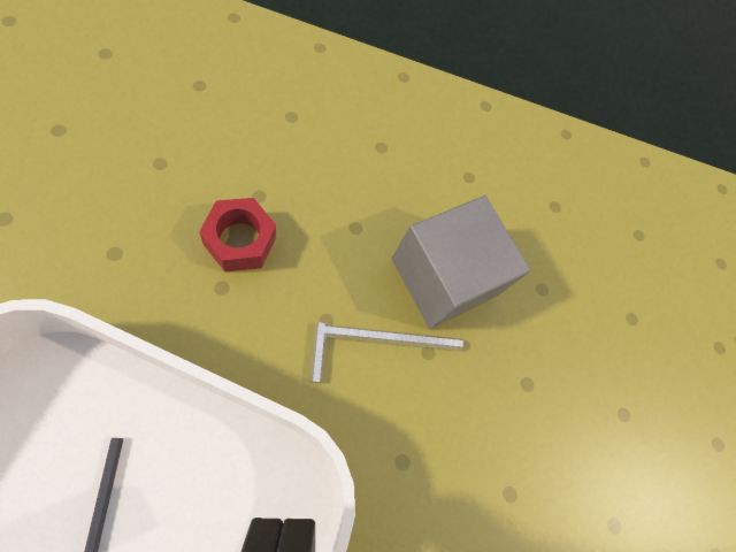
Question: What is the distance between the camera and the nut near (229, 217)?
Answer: Around 21.2 centimetres.

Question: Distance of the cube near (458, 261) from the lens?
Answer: Around 19.2 centimetres.

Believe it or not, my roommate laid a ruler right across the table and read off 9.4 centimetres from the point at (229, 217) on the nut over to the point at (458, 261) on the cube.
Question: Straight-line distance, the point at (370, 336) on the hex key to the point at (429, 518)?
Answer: Around 7.1 centimetres.

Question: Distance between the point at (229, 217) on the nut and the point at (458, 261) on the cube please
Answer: 9.4 centimetres.

